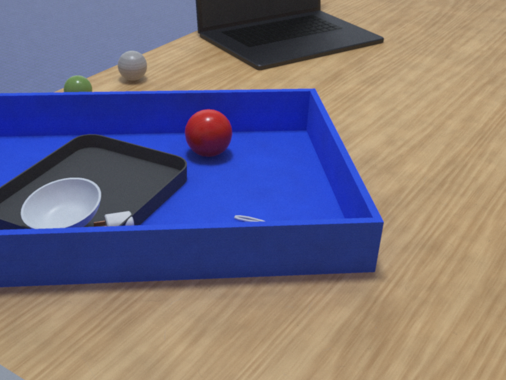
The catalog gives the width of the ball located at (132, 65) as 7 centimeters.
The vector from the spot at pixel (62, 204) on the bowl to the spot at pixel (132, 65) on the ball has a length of 63 centimeters.
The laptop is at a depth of 209.2 centimeters.
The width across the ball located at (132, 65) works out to 7 centimeters.
